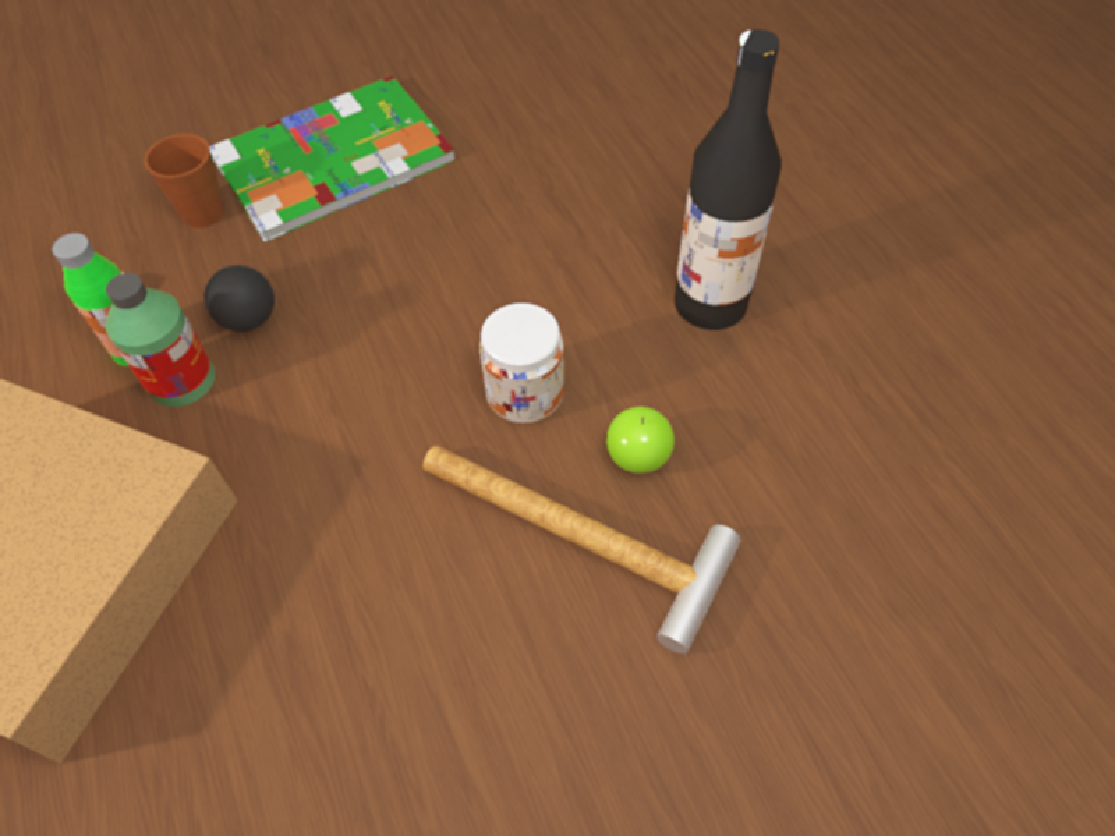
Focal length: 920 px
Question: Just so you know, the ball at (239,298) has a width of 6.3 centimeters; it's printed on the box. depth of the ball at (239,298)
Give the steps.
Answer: Physical size = 6.3 cm (from the question)
Endpoints: (214, 274), (263, 322)
Apparent size = √((263 - 214)² + (322 - 274)²) = 69 px
Distance from the camera = focal length × physical size / apparent size = 920 × 6.3 / 69 = 84.0 cm
